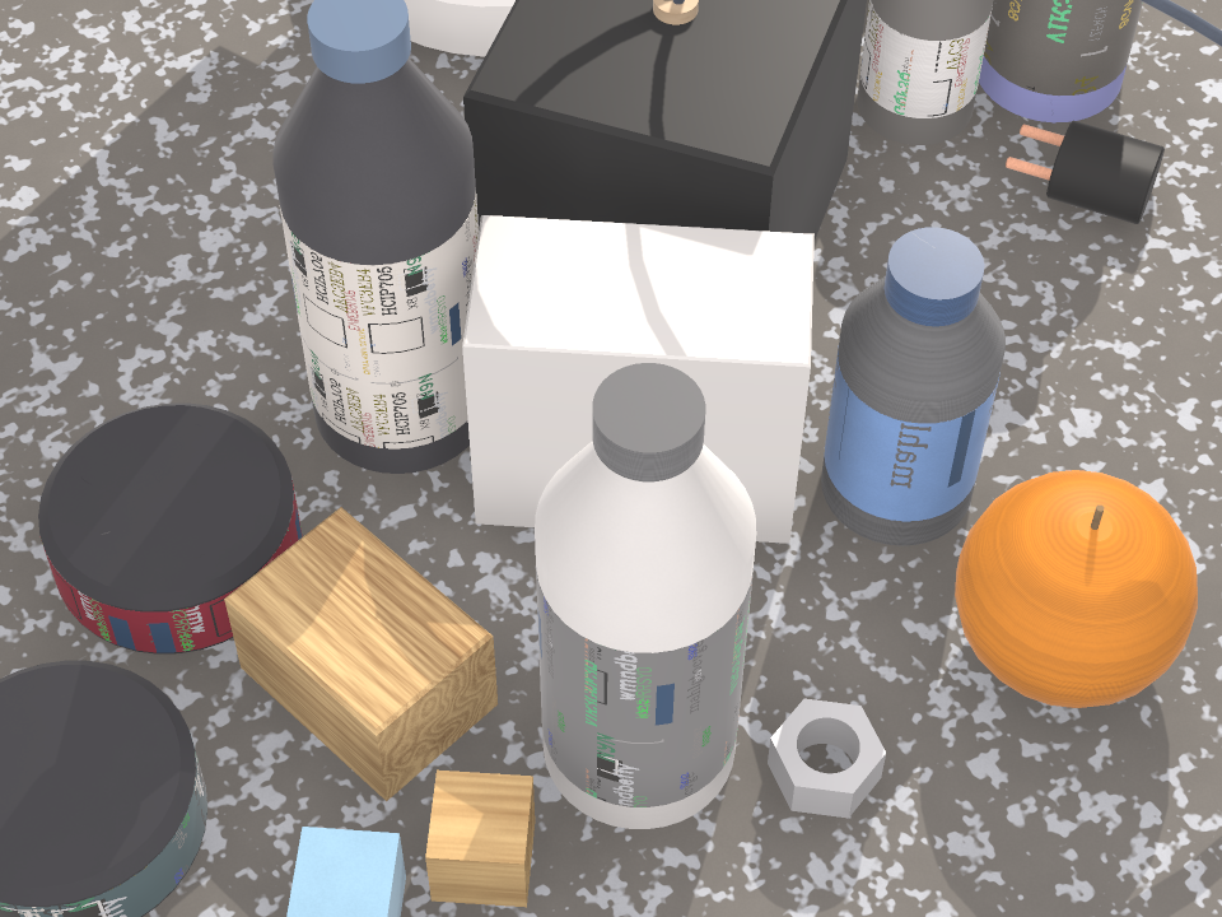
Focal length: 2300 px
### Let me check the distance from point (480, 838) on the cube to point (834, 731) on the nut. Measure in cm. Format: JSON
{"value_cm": 12.4}

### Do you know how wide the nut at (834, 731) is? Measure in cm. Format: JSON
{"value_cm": 3.6}

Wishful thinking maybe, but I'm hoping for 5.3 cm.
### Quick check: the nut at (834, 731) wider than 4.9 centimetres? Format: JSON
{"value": false}

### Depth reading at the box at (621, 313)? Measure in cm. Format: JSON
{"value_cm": 73}

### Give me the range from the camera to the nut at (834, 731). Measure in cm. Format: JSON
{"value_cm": 74.5}

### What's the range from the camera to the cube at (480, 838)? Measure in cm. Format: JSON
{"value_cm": 69.8}

